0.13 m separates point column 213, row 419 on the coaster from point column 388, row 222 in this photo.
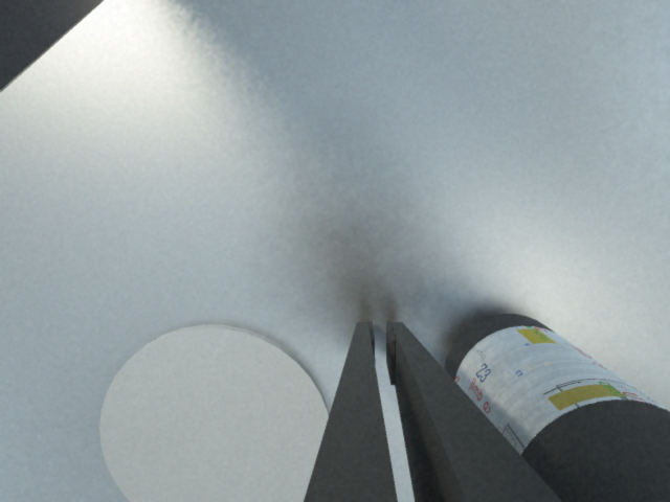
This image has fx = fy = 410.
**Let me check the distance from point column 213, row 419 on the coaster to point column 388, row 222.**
Between point column 213, row 419 on the coaster and point column 388, row 222, the distance is 0.13 m.

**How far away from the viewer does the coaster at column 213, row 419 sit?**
The camera is separated from the coaster at column 213, row 419 by 0.21 m.

